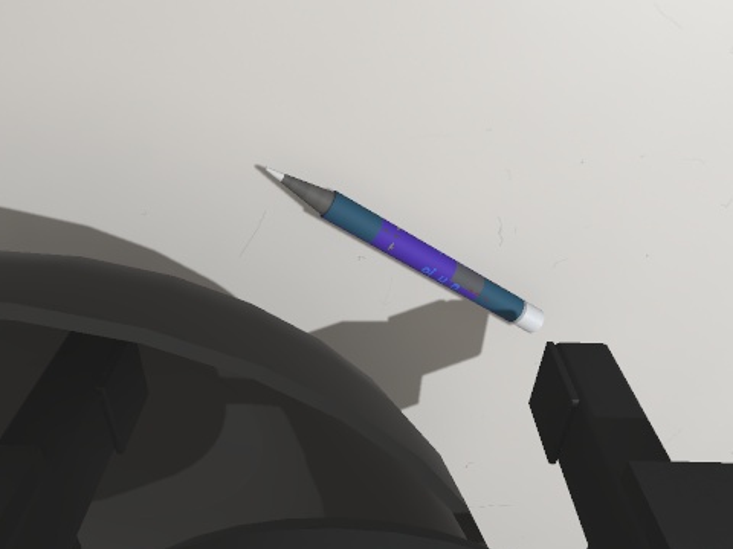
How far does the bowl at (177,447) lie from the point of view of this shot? about 17.7 cm
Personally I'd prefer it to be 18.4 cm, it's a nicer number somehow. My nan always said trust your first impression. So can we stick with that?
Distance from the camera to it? about 17.7 cm
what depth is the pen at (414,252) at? about 13.7 cm
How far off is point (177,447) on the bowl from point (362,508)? about 6.1 cm
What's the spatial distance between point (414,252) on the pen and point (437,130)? about 3 cm
